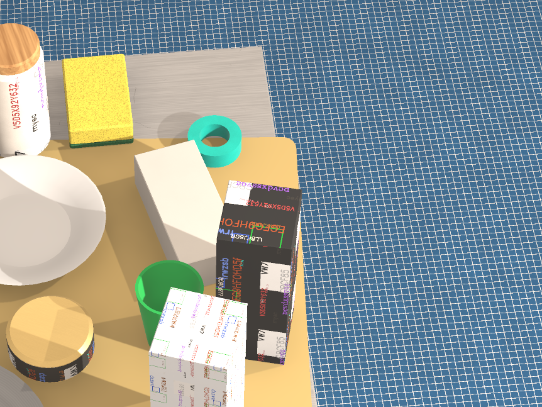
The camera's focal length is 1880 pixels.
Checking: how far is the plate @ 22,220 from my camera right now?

approximately 195cm

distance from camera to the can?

approximately 182cm

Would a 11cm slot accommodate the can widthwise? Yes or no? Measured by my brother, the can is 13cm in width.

no

